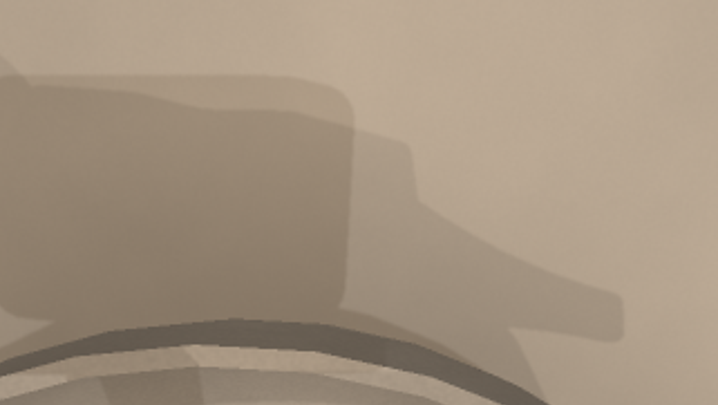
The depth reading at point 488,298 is 16.1 cm.
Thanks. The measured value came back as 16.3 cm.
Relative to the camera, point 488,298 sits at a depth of 16.3 cm.
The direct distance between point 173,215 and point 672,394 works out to 10.5 cm.
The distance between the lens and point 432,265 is 16.2 cm.
